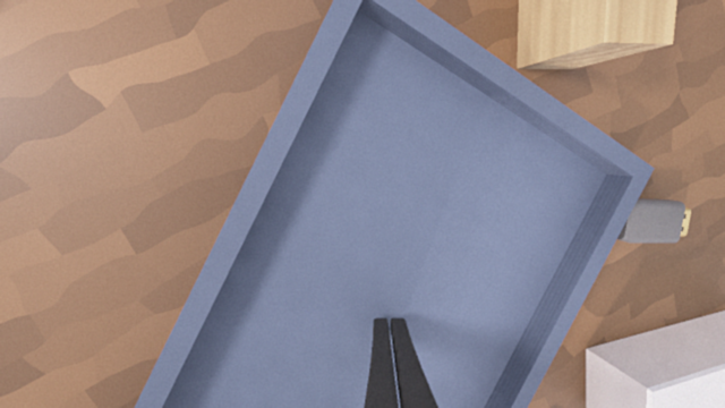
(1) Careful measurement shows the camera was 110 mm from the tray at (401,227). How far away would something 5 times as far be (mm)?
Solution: That comes to 550 mm.
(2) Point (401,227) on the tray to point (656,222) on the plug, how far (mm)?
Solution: 89 mm
